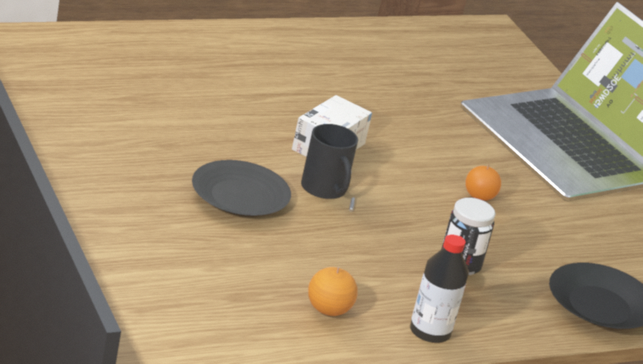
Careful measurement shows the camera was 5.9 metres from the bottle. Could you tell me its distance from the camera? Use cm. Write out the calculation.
Distance from the camera ≈ 590.0 cm, as given
So the depth is 590.0 cm.
